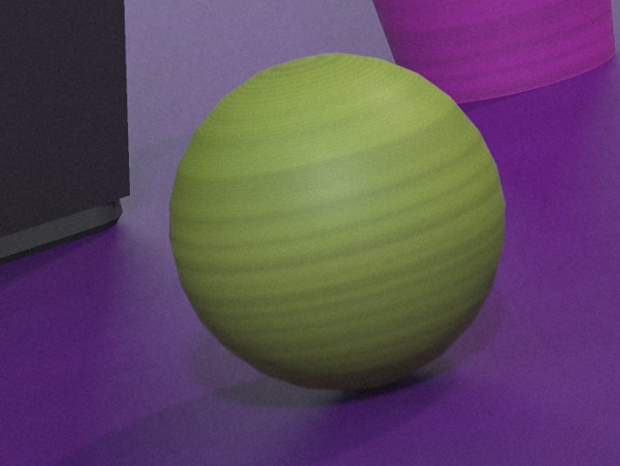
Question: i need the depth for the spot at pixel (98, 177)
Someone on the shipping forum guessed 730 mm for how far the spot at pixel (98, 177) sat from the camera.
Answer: Roughly 643 mm.

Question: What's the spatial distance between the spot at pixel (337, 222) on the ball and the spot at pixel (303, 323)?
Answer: Roughly 18 mm.

